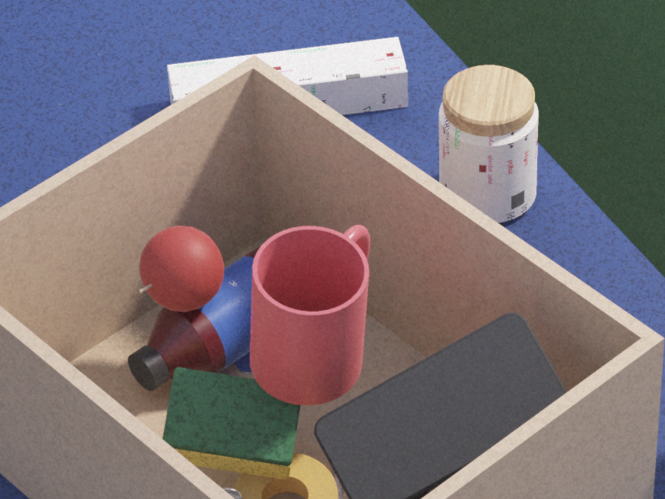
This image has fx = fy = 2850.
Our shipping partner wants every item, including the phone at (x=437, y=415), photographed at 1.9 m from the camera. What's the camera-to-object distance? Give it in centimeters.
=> 187
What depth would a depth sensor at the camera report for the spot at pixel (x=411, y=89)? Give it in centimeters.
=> 229
